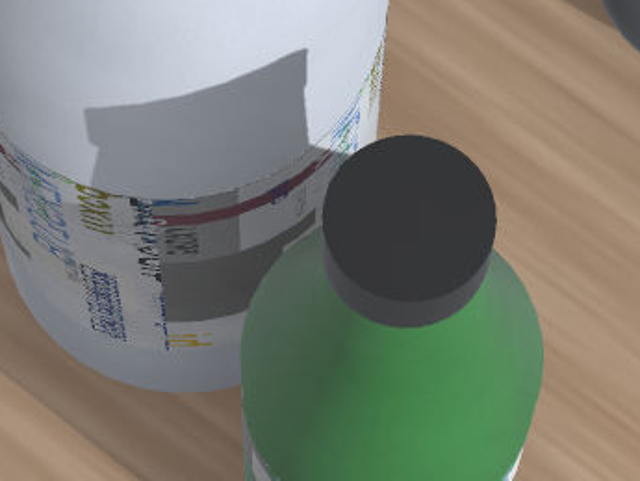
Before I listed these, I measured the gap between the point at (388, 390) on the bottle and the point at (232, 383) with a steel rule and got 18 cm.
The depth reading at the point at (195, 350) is 79 cm.
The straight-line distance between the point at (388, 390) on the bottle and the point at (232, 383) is 18 cm.
